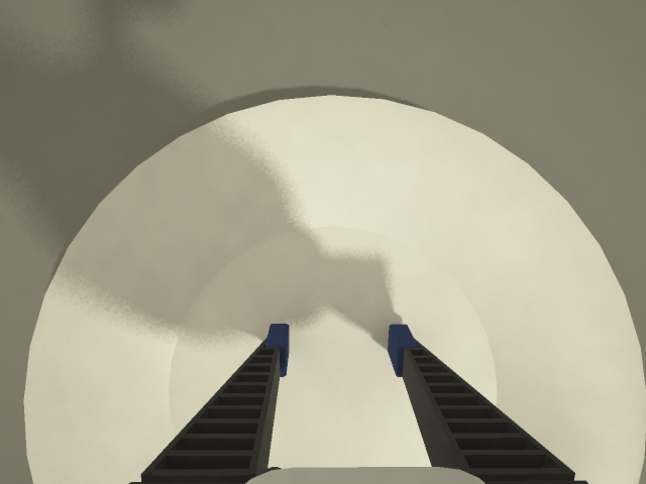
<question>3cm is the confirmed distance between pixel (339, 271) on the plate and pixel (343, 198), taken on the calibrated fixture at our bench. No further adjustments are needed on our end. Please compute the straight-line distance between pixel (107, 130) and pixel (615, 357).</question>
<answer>about 22cm</answer>
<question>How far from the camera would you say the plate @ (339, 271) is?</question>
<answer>about 16cm</answer>
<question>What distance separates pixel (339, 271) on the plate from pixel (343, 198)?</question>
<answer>3cm</answer>
